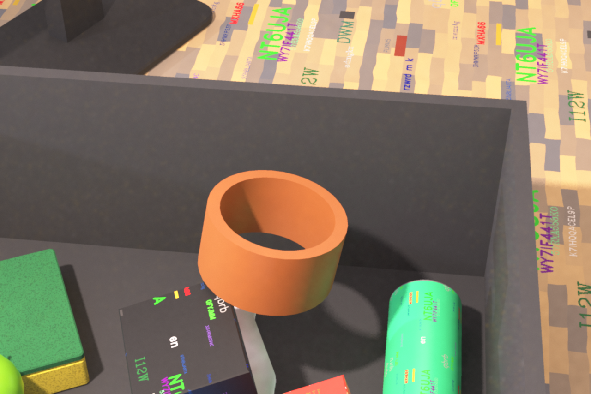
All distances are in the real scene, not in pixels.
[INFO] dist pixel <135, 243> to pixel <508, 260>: 32.3 cm
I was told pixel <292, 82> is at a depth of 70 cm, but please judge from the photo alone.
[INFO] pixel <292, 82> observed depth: 106 cm
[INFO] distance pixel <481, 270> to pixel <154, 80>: 29.5 cm
